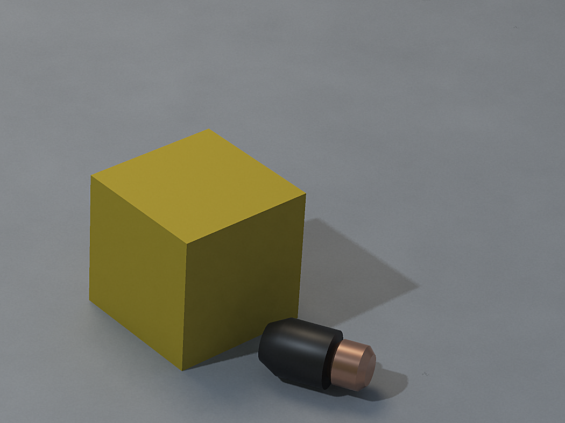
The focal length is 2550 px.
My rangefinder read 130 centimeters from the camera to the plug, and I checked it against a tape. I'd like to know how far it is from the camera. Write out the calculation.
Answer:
Depth = 130.0 cm (your figure)
So the depth is 130.0 cm.
